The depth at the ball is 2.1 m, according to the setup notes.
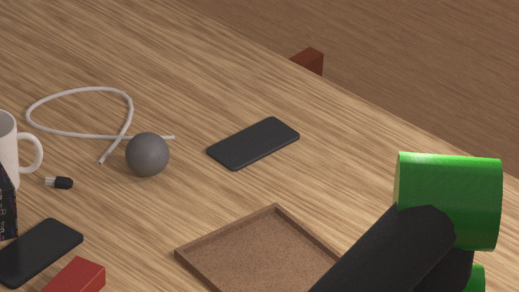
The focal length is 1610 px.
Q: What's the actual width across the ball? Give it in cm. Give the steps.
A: Depth: about 210.0 cm (given)
Edges: (125, 154), (169, 154)
Apparent span = 169 - 125 = 44 px
True span = depth * apparent span / focal length = 210.0 * 44 / 1610 = 5.7 cm
